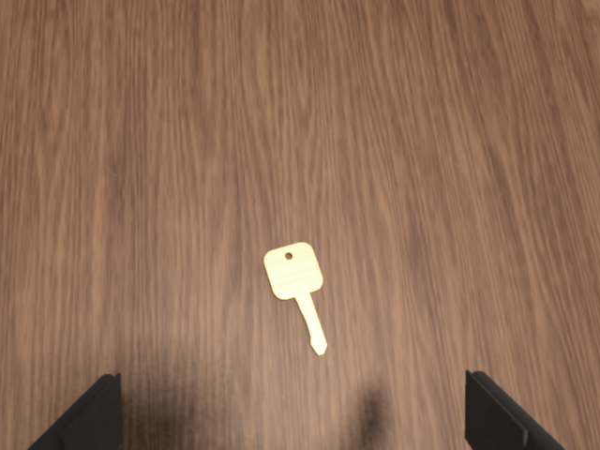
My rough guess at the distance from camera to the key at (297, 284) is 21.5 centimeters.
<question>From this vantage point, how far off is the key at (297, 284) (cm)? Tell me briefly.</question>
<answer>Close to 25.9 centimeters.</answer>
